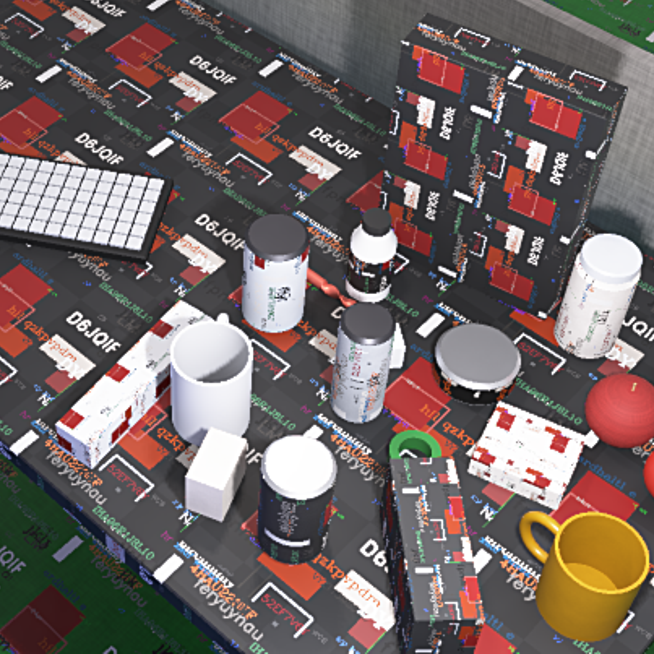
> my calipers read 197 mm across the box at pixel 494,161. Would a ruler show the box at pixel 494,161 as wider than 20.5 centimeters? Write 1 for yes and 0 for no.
0
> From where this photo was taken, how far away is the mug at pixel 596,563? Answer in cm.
112.6
